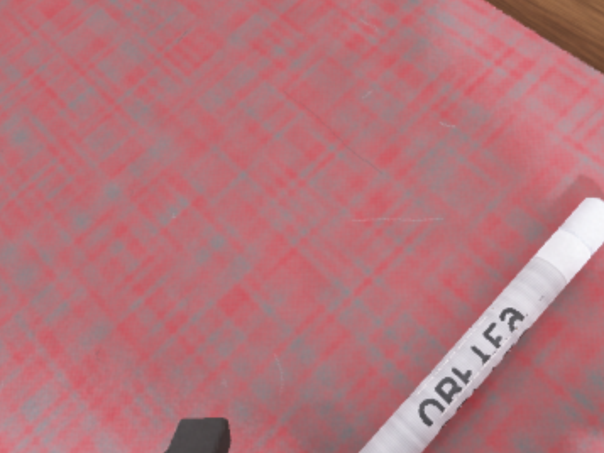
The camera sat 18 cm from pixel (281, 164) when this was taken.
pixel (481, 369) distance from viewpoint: 13.2 cm
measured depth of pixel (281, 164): 18 cm
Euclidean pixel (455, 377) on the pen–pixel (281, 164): 8.3 cm
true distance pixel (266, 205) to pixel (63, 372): 7.2 cm
